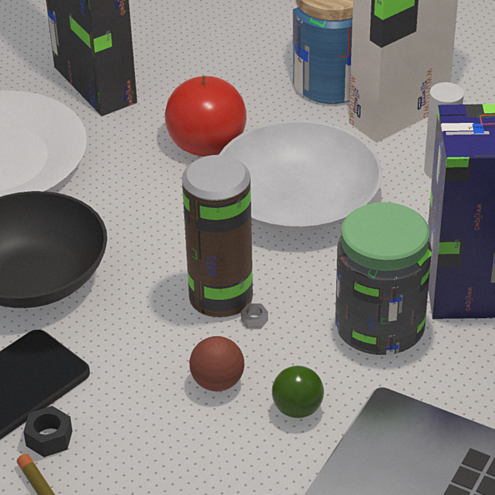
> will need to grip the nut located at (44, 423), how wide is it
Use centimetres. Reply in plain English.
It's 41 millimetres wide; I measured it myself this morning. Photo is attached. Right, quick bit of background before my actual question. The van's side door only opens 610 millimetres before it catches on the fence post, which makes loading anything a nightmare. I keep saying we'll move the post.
The physical width of the nut located at (44, 423) comes out to 4.1cm.
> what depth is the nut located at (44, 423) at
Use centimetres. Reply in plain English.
Seen from the camera, the nut located at (44, 423) lies at a depth of 130.2cm.
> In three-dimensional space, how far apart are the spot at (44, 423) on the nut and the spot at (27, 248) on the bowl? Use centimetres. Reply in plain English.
The 3D distance between the spot at (44, 423) on the nut and the spot at (27, 248) on the bowl comes to 23.7cm.
